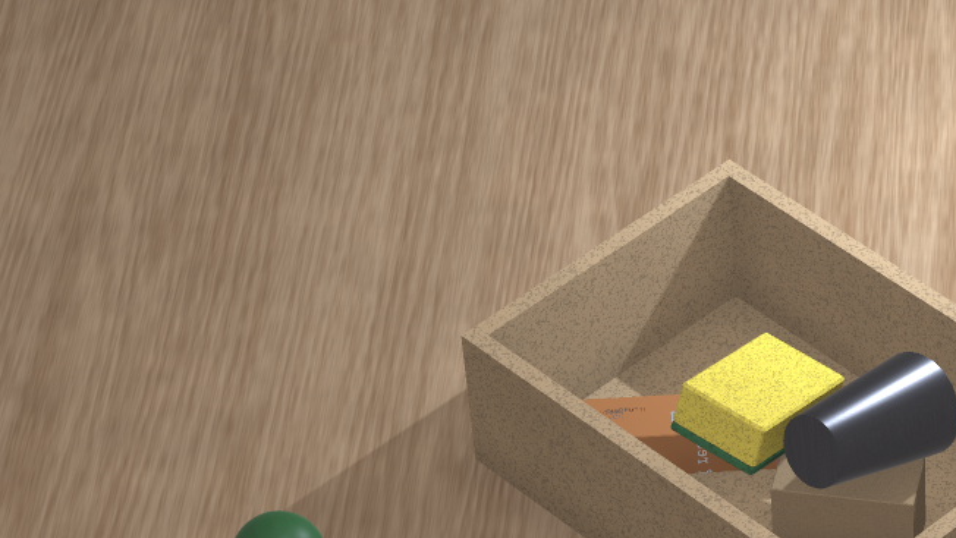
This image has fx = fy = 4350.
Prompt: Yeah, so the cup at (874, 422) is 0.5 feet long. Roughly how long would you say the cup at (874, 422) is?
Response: The span of the cup at (874, 422) along its longest direction is 0.5 feet.

